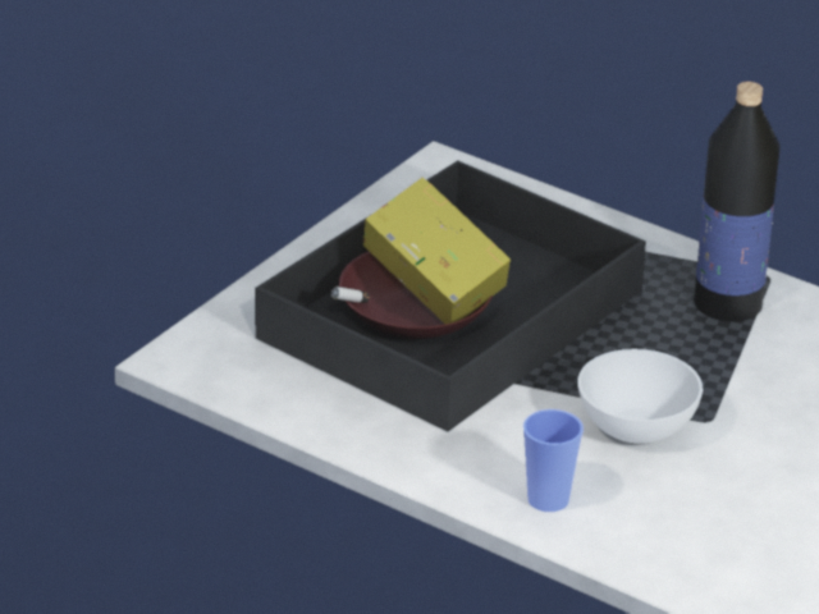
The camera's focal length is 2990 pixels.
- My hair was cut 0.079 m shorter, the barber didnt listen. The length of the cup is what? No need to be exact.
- 0.1 m
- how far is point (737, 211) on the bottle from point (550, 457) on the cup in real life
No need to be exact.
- 0.5 m
